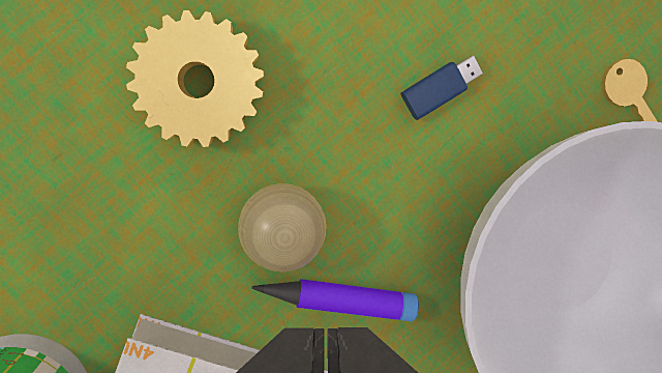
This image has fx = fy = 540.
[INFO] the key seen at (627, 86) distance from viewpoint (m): 0.3
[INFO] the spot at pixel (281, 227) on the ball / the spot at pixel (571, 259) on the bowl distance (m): 0.174
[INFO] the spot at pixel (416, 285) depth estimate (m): 0.304
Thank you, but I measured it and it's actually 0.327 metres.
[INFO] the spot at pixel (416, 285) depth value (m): 0.327
